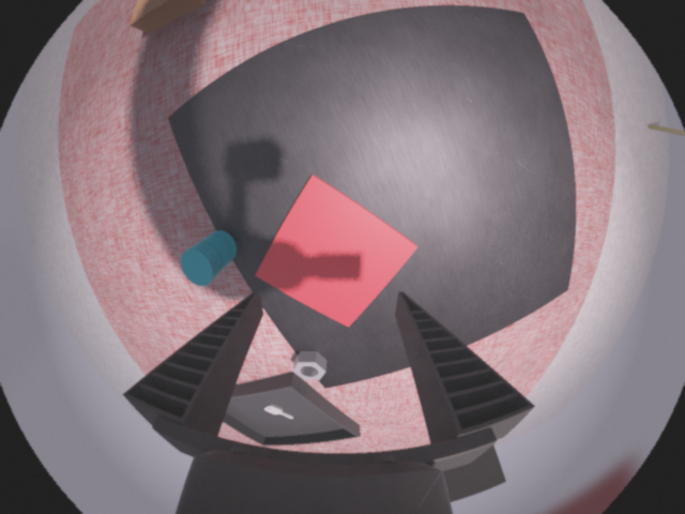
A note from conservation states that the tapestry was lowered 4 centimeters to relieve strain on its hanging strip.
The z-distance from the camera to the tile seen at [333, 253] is 18 centimeters.
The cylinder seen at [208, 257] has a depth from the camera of 14 centimeters.
